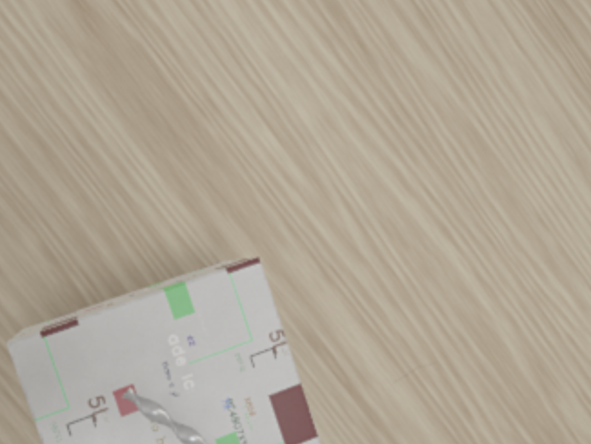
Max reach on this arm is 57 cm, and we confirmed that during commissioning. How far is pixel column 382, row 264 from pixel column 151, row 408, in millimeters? 142 millimetres
